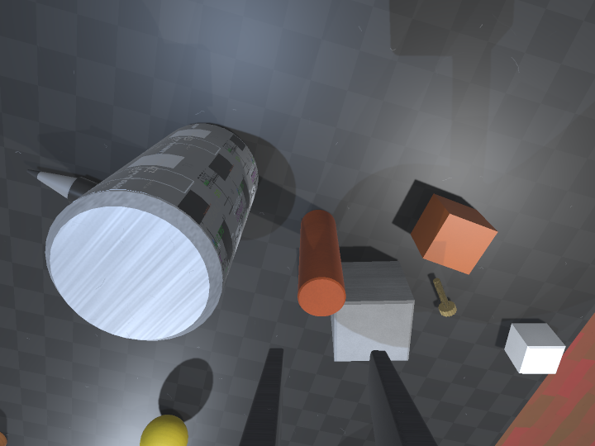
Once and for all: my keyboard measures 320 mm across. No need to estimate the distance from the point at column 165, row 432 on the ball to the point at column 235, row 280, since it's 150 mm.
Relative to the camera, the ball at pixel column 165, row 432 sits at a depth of 321 mm.
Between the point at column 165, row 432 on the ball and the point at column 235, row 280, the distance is 150 mm.
